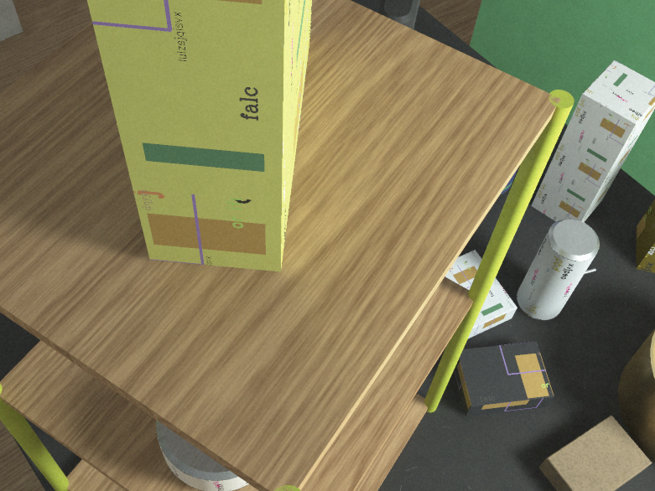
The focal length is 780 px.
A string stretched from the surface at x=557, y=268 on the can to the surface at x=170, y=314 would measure 21.6 inches.
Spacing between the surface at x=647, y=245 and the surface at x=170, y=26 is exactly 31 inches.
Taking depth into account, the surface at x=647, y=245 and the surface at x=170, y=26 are 31 inches apart.
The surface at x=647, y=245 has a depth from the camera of 35.9 inches.
